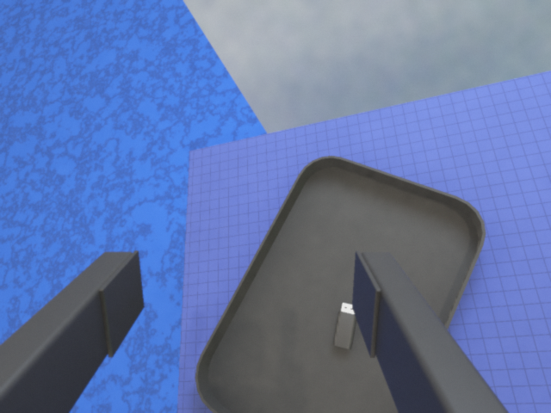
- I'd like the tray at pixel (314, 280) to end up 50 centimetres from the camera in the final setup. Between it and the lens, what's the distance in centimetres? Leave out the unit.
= 41.6
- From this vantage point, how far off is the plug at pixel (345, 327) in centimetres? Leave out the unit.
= 38
